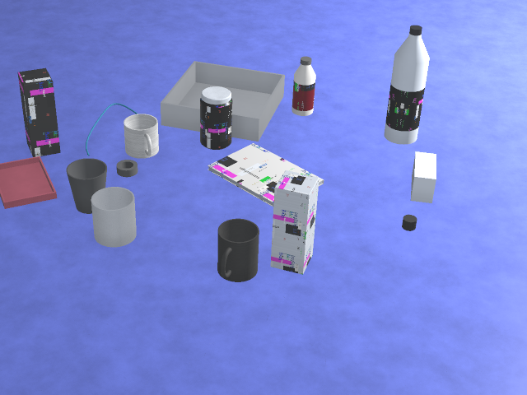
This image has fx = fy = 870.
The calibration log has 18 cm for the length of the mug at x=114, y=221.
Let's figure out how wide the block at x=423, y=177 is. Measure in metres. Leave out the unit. 0.08
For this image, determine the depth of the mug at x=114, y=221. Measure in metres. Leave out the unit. 2.51
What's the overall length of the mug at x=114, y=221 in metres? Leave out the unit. 0.18
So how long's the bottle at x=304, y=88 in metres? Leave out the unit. 0.22
